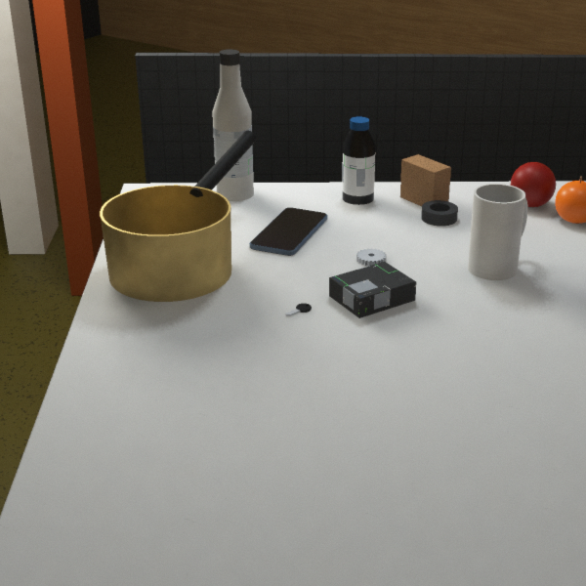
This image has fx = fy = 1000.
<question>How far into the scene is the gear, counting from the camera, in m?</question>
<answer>1.4 metres</answer>
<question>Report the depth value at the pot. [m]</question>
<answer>1.26 metres</answer>
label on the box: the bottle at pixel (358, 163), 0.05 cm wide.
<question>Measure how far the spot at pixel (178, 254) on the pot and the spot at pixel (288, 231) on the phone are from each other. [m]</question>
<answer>0.25 metres</answer>
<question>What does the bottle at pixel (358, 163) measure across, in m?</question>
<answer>That 0.05 cm doesn't fit this picture. I'd estimate 0.05 metres.</answer>
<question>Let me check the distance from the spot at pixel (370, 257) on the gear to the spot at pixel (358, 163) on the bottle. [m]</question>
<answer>0.21 metres</answer>
